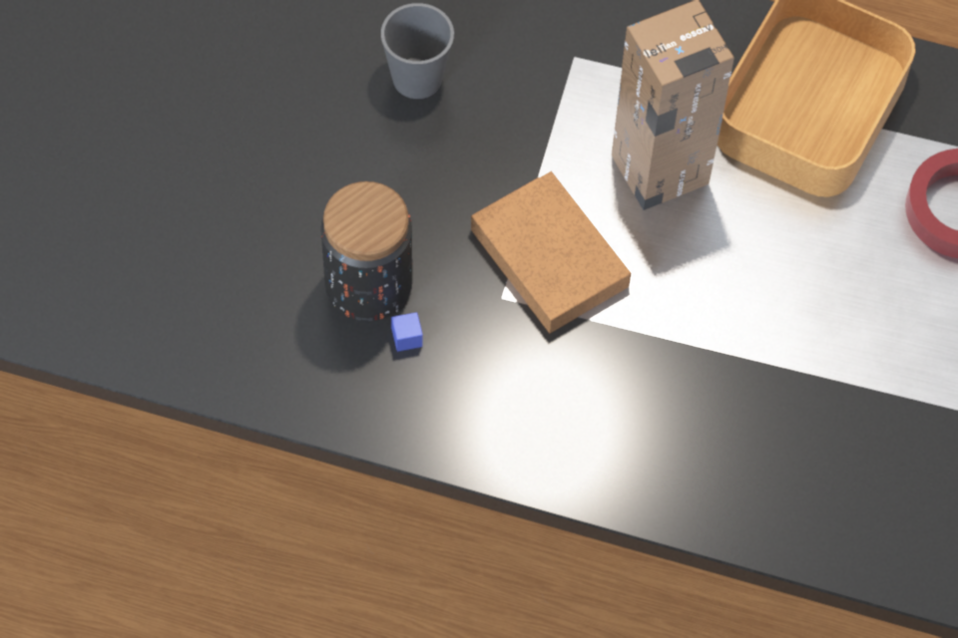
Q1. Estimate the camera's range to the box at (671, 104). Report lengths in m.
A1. 2.23 metres.

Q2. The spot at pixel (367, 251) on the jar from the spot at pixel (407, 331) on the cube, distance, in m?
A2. 0.11 metres.

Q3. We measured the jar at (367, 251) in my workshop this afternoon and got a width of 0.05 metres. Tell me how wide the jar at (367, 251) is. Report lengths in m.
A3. 0.05 metres.

